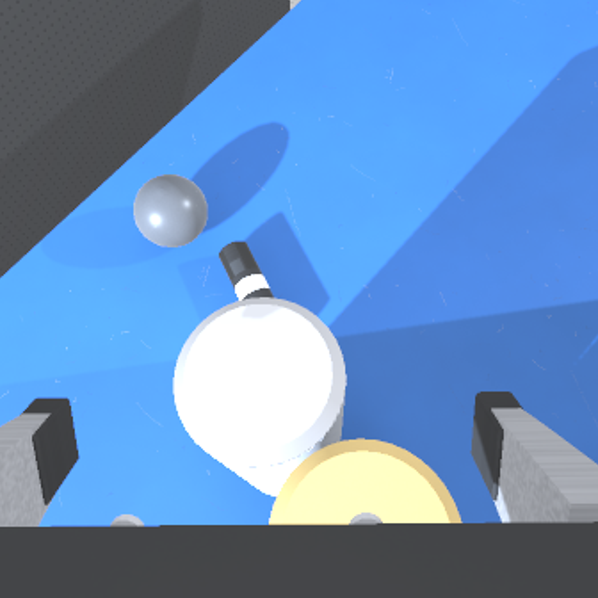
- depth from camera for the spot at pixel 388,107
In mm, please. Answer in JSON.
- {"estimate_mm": 375}
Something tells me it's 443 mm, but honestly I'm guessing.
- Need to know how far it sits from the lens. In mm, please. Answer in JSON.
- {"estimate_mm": 375}
